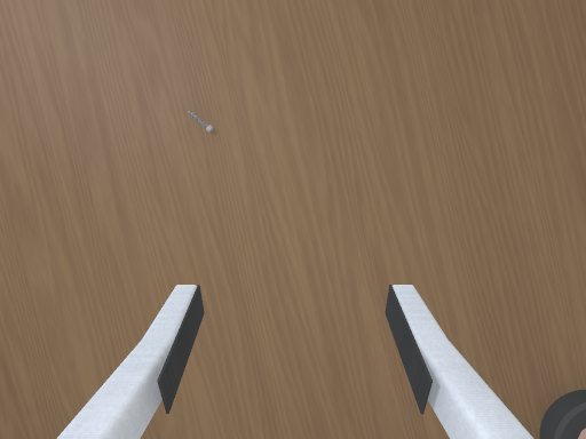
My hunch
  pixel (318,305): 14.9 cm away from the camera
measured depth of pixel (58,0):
31.7 cm
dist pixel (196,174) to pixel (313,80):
14.6 cm
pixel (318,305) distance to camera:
32 cm
